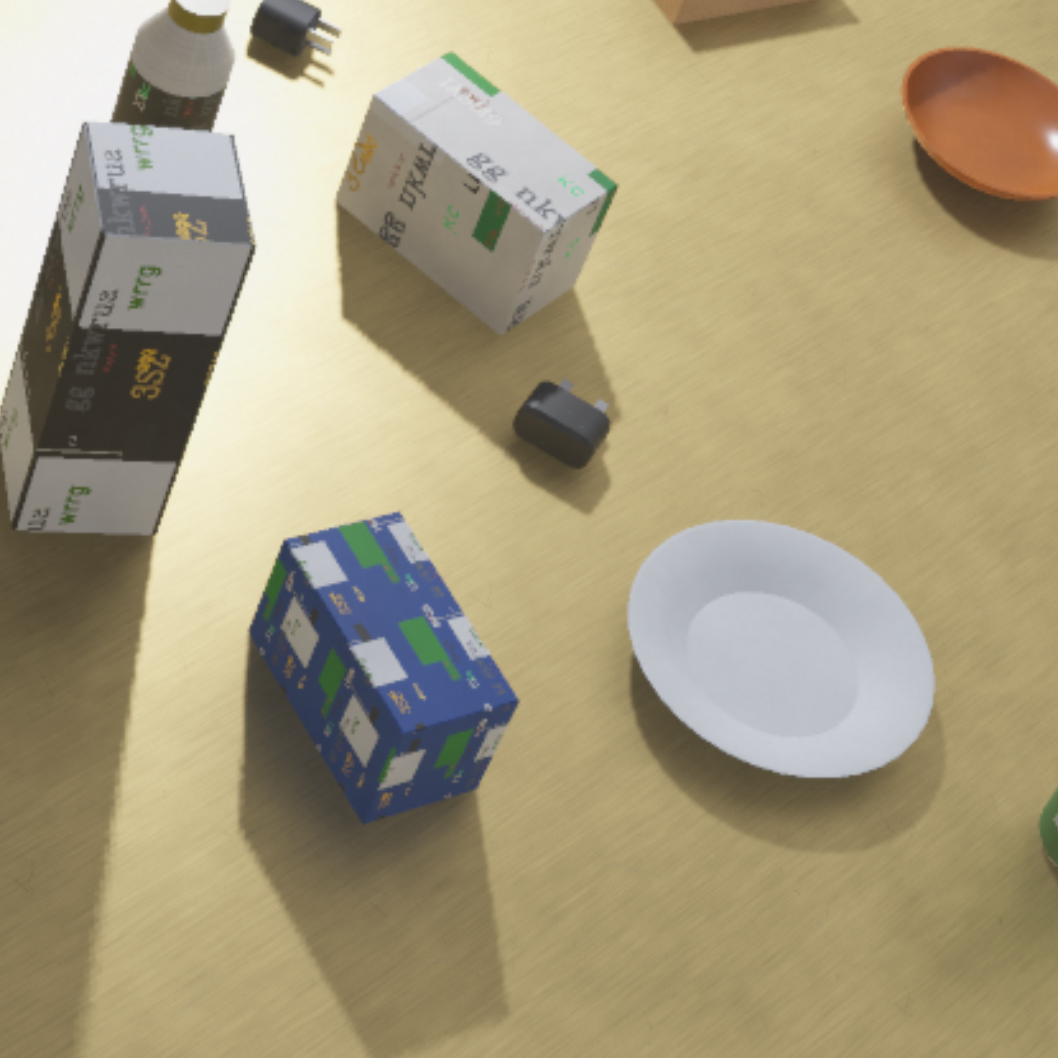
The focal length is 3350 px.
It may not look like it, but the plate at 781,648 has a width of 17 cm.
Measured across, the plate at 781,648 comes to 17 cm.
